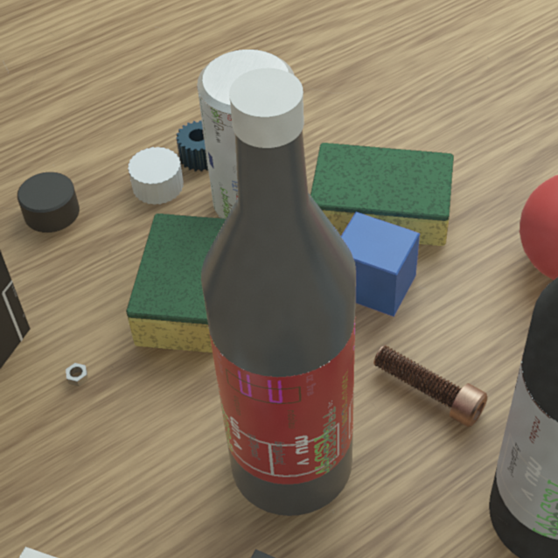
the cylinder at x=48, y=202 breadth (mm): 41
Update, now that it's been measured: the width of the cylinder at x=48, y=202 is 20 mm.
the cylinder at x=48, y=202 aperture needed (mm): 20
